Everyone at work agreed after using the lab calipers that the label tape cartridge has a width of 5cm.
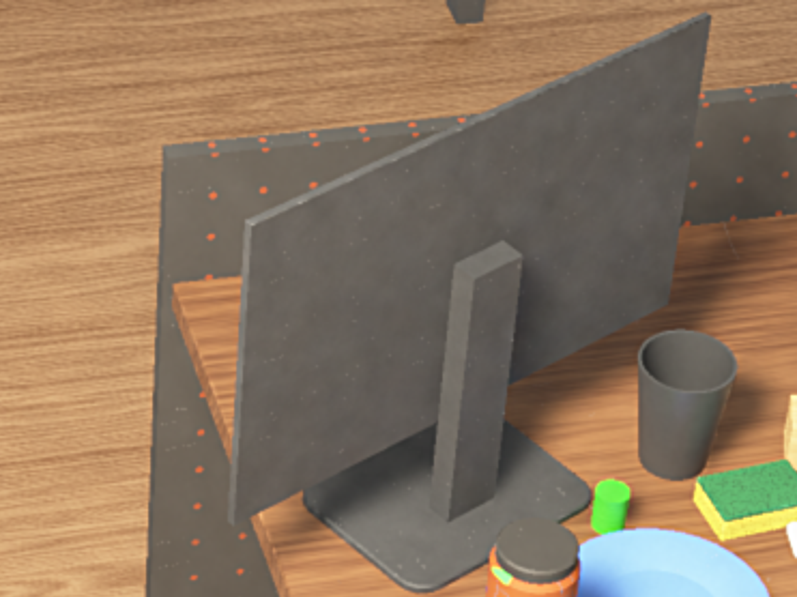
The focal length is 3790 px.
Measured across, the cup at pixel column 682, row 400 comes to 8cm.
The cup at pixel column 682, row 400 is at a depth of 333cm.
